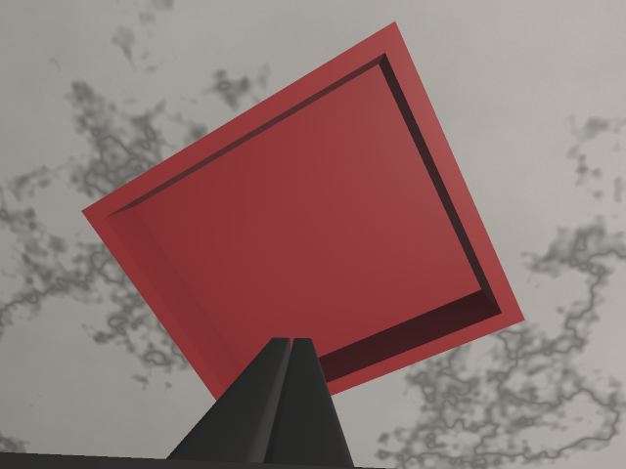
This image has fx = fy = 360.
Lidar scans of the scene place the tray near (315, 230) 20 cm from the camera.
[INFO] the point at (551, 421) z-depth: 23 cm
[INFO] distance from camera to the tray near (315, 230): 20 cm
